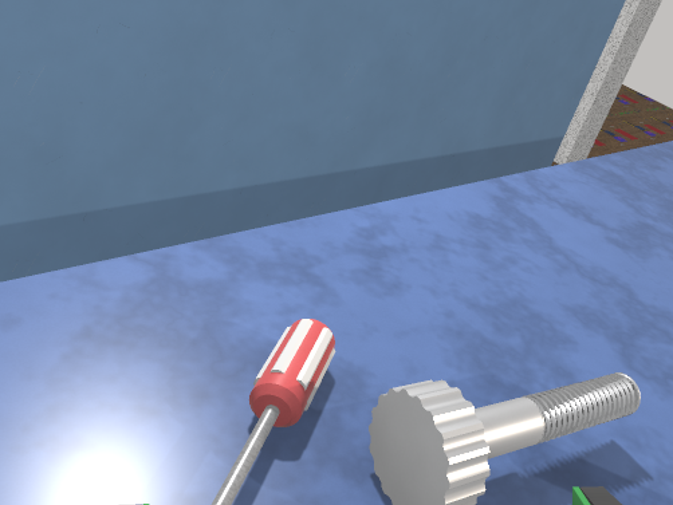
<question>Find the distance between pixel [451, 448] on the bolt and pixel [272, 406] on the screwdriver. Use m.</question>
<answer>0.072 meters</answer>
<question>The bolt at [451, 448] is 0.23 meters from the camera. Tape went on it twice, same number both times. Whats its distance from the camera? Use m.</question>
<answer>0.23 meters</answer>
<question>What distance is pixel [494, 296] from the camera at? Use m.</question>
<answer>0.398 meters</answer>
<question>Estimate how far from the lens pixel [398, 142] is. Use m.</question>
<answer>0.811 meters</answer>
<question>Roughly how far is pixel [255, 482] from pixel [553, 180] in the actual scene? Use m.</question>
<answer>0.407 meters</answer>
